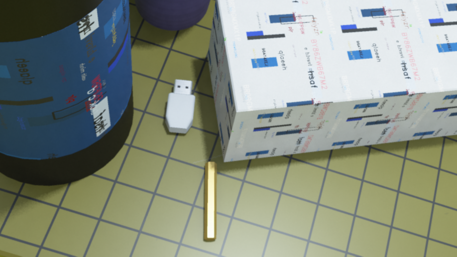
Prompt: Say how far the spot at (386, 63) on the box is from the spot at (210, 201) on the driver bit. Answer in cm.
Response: 12.4 centimeters

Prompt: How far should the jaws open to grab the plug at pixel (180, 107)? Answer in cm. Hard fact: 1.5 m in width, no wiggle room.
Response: That 1.5 m doesn't fit this picture. I'd estimate 1.5 centimeters.

